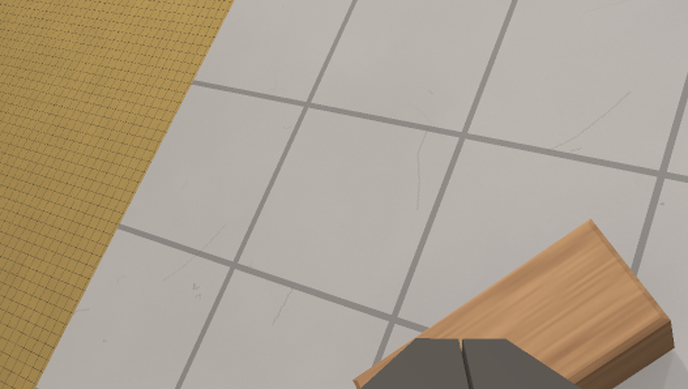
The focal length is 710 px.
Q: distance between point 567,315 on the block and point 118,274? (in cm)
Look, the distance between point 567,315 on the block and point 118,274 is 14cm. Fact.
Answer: 14
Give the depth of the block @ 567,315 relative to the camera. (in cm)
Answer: 12.9
